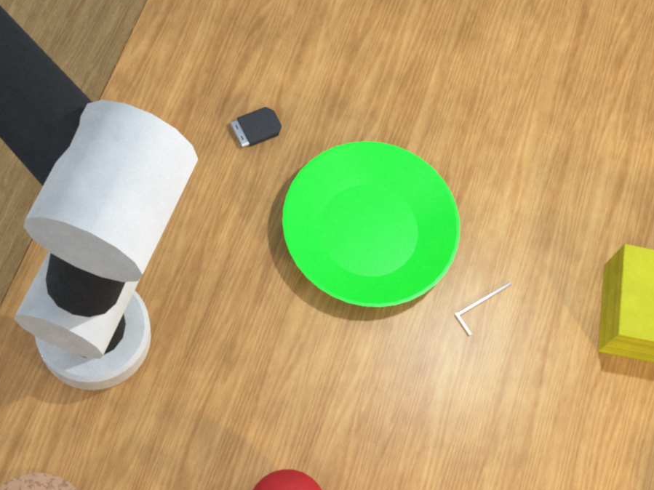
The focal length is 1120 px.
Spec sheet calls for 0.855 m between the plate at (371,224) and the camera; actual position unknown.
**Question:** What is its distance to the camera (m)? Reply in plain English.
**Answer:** Depth: 1.058 m.

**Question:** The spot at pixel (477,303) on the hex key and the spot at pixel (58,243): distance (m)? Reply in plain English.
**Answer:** Around 0.493 m, point to point.

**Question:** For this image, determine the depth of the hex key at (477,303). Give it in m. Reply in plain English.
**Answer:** About 1.041 m.

